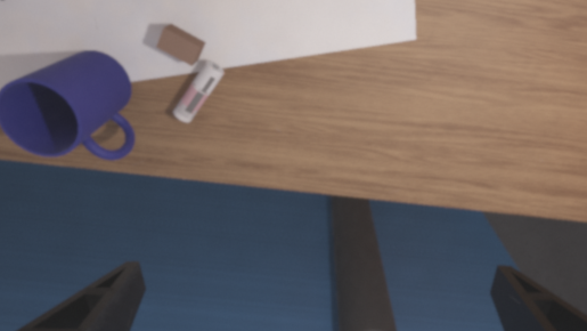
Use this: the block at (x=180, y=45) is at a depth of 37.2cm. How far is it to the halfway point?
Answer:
That comes to 18.6cm.
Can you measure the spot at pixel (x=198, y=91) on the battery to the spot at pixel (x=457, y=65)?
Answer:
I get 24.7cm.
